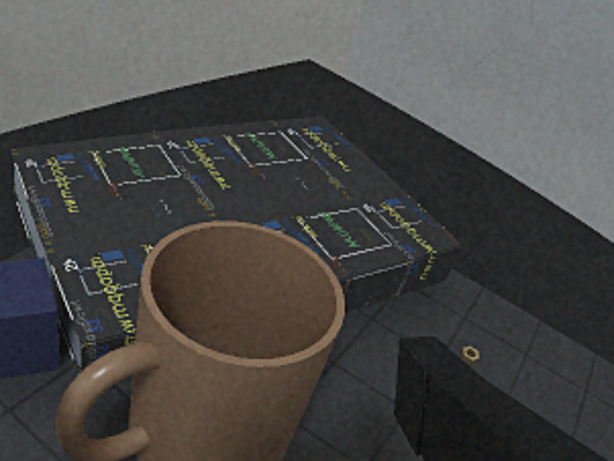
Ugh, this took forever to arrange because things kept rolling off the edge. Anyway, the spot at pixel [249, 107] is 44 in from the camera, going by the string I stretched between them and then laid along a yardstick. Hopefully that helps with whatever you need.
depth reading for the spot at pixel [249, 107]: 44 in.
